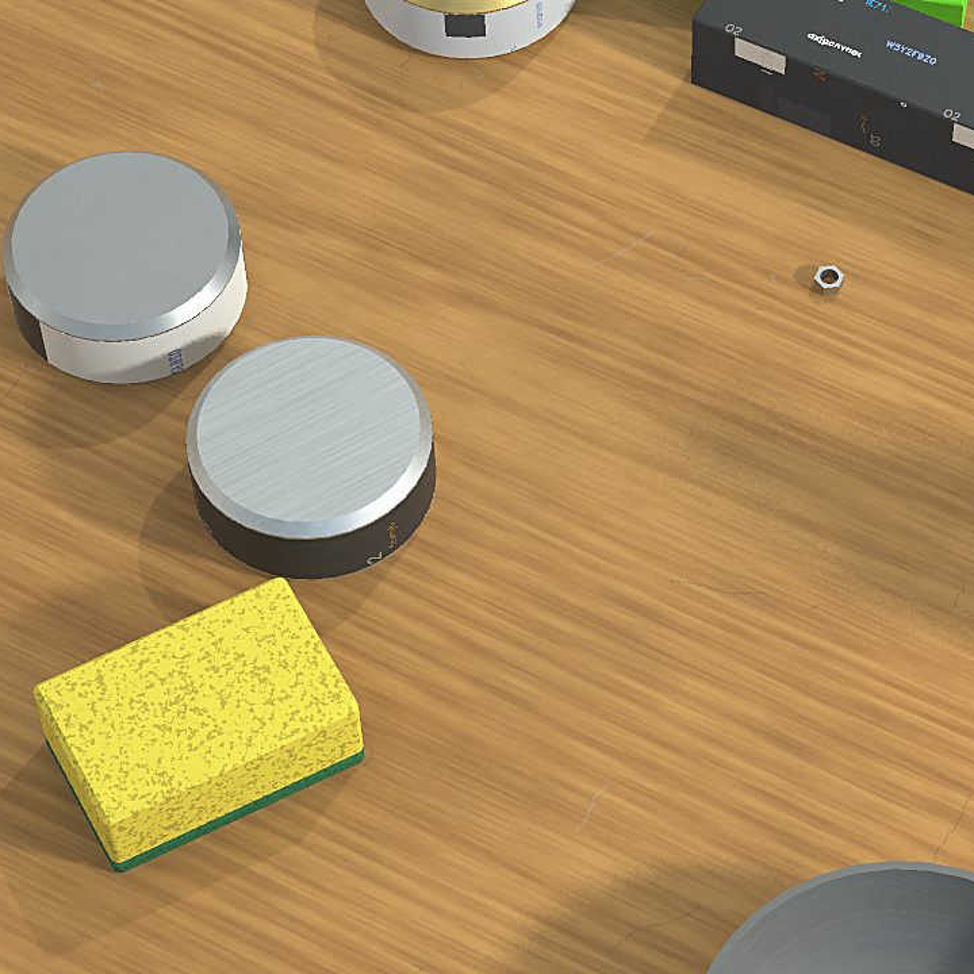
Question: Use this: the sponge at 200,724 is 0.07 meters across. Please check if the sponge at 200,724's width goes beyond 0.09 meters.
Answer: nope

